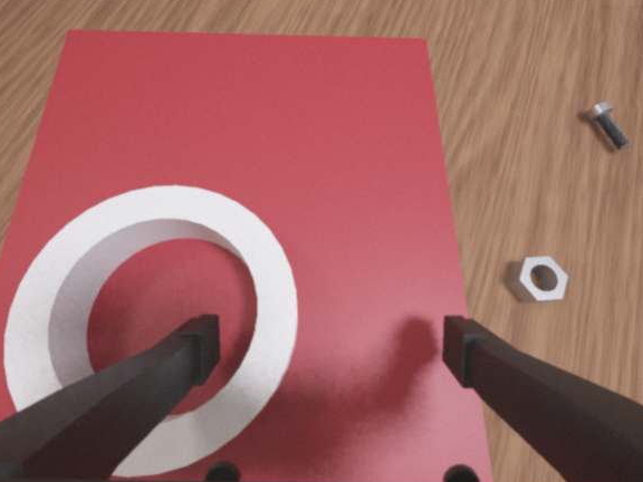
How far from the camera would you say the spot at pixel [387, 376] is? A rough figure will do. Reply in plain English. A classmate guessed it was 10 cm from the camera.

The z-distance from the camera to the spot at pixel [387, 376] is 15 cm.

